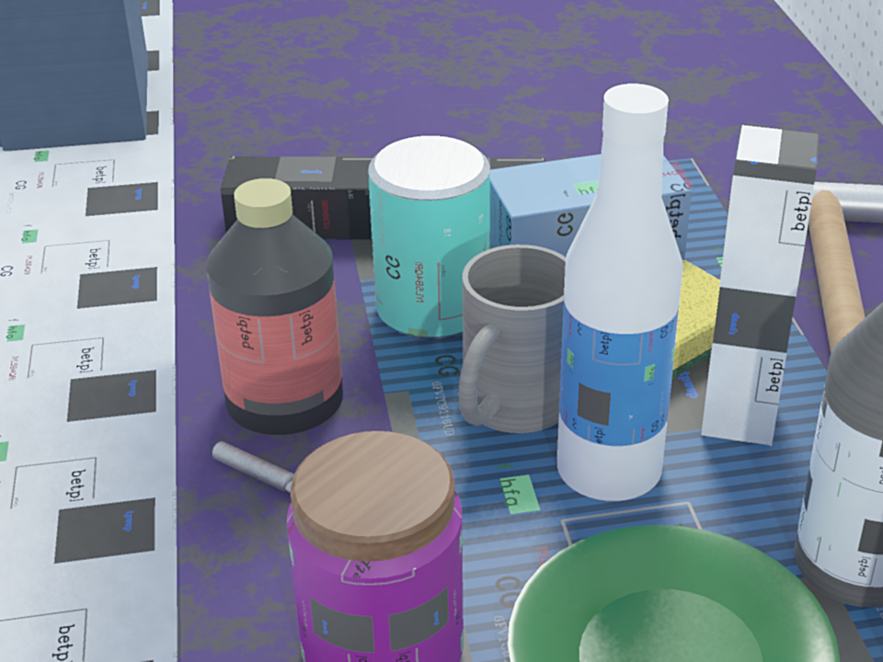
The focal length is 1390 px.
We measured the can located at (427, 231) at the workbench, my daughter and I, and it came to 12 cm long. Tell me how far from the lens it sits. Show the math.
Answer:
Real size = 12.0 cm (your figure)
Edge pixels: (429, 136), (429, 338)
Size in pixels = 338 − 136 = 202 px
Depth = focal length × real size ÷ size in pixels = 1390 × 12.0 ÷ 202 = 82.6 cm
